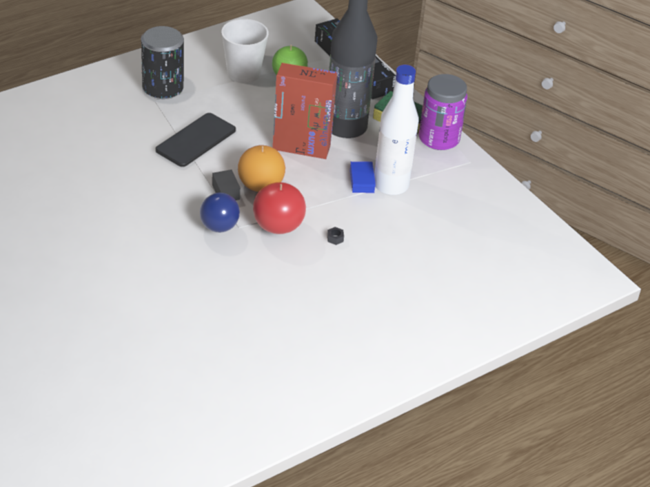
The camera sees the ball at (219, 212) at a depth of 7.3 ft.
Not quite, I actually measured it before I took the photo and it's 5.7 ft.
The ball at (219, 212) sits 5.7 ft from the camera.
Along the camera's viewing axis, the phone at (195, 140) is 6.2 ft out.
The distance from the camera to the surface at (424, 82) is 9.6 ft.
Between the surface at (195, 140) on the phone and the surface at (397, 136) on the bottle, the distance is 0.9 ft.
